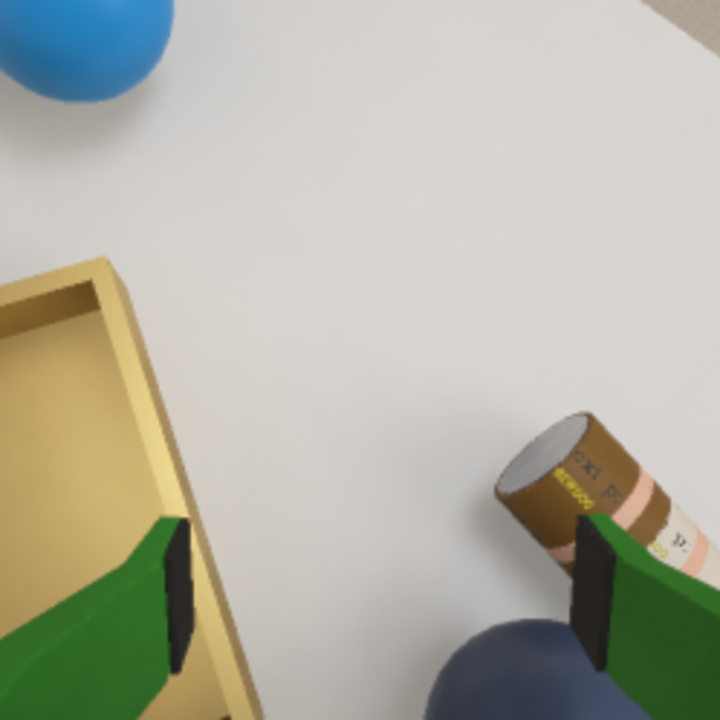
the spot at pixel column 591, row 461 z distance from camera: 17.4 centimetres.
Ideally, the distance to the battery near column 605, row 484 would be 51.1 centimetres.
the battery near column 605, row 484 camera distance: 17.4 centimetres.
